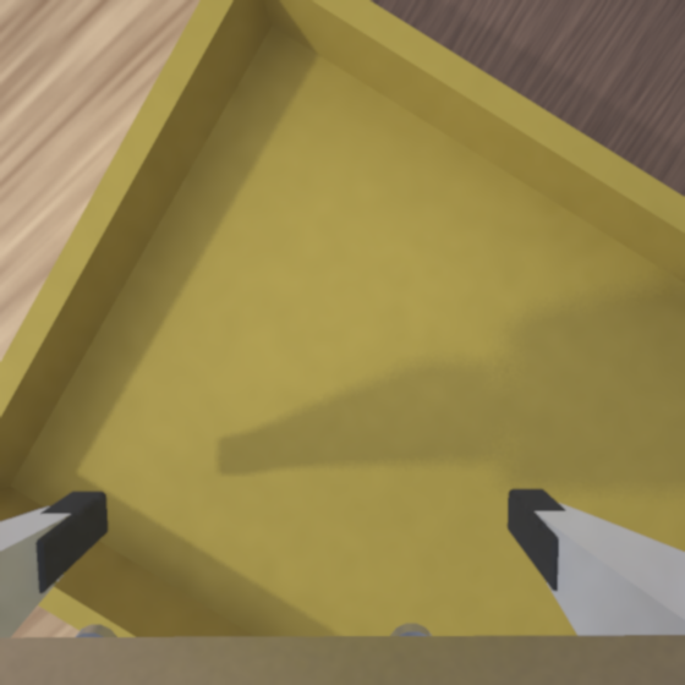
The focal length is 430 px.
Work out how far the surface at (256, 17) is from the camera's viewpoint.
Around 12.1 centimetres.
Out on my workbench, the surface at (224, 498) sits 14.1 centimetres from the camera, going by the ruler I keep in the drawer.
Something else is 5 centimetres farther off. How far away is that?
19.1 centimetres.
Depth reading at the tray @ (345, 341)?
Around 13.6 centimetres.
